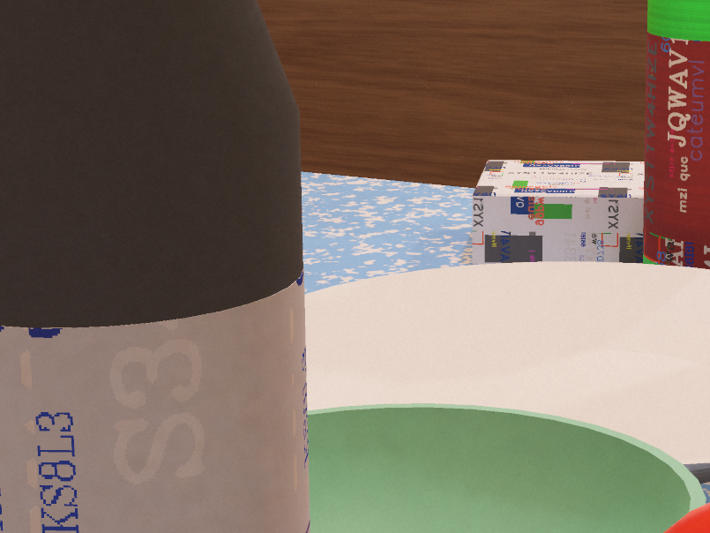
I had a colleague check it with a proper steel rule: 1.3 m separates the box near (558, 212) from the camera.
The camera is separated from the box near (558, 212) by 1.3 m.
